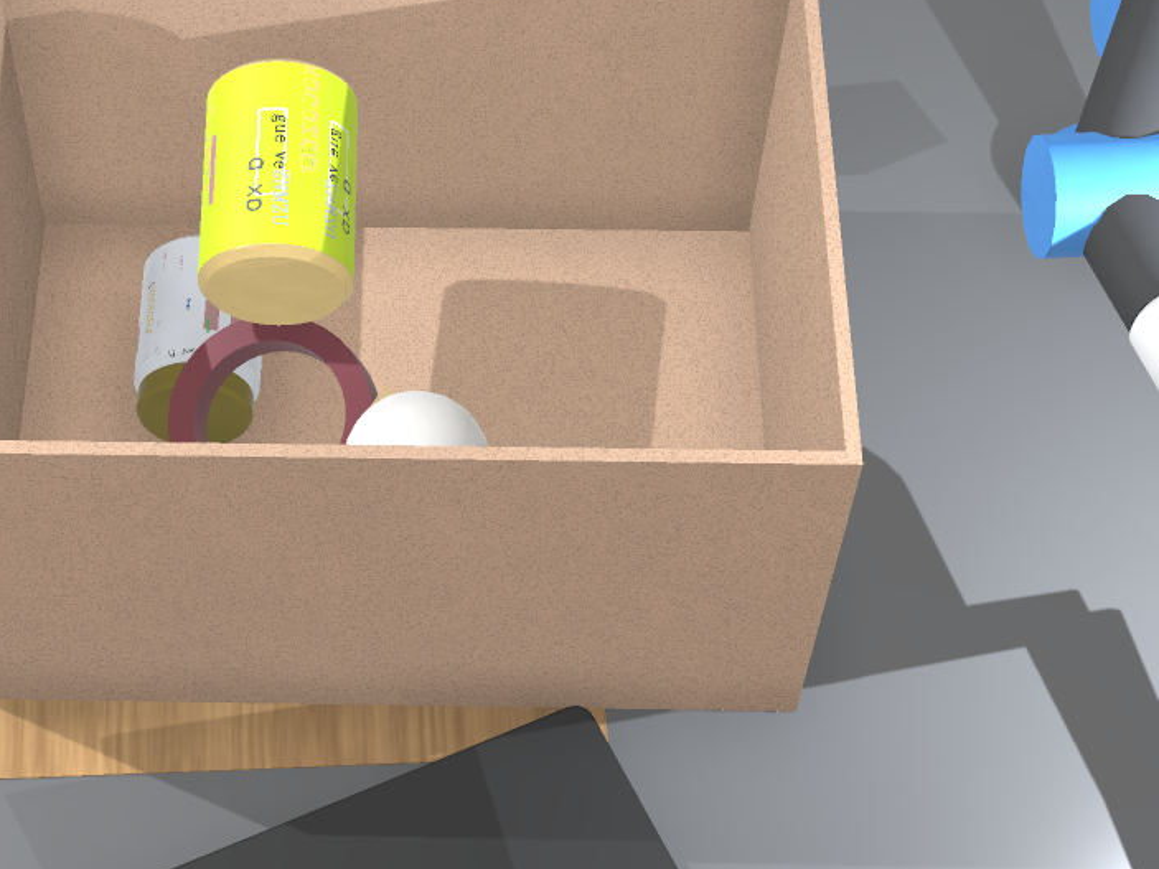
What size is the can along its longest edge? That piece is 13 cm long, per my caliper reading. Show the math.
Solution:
True size ≈ 13.0 cm (your figure)
No estimate is needed, so the answer is 13.0 cm.
